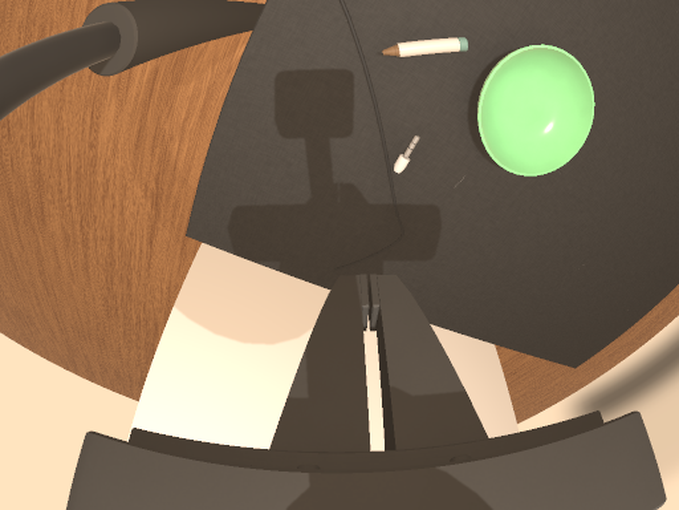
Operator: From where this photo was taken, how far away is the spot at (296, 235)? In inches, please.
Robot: 18 in
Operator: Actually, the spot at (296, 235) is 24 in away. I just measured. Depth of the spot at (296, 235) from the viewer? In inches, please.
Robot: 24 in
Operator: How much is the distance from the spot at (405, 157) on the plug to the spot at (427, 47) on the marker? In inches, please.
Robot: 7 in
